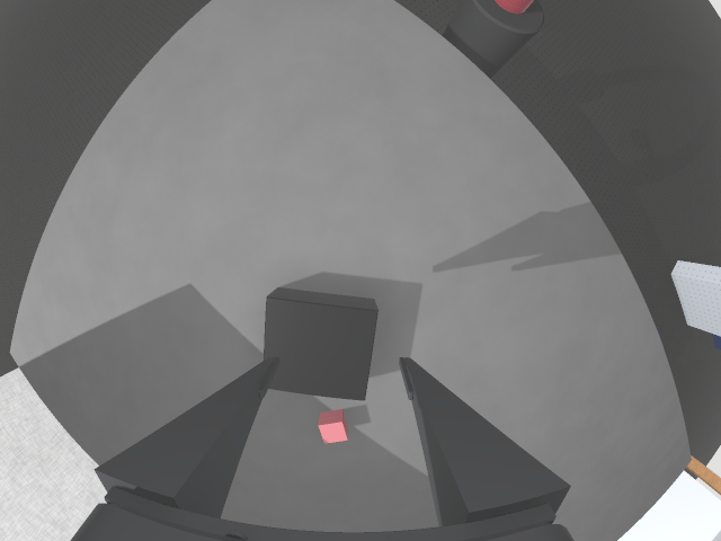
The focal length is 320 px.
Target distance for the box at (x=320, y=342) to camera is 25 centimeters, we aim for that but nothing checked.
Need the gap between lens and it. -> 23 centimeters
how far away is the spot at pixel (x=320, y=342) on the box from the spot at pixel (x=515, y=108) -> 28 centimeters
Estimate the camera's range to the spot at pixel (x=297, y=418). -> 29 centimeters
